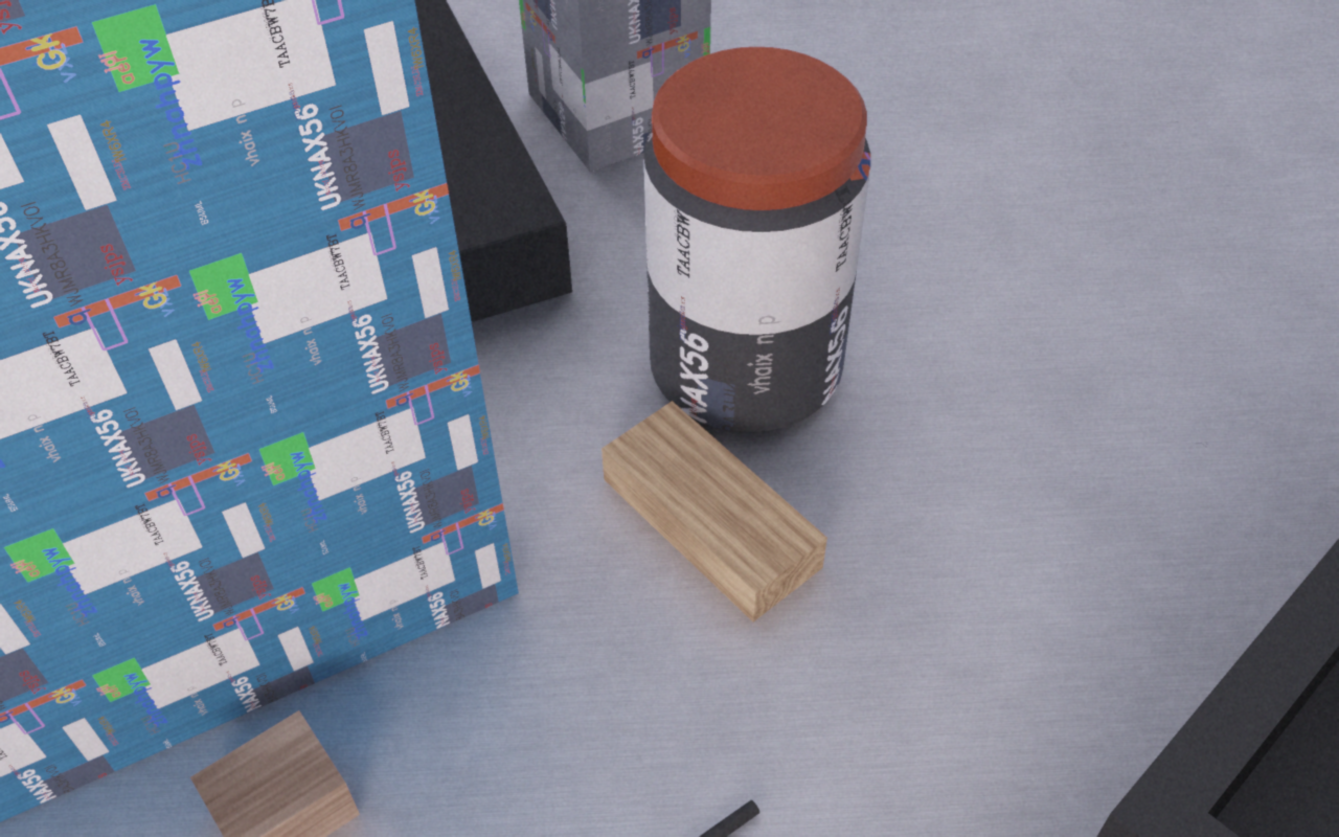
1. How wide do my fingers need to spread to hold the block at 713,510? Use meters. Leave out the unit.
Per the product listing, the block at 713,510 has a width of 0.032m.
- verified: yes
0.032
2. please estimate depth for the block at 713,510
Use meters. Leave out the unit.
0.399
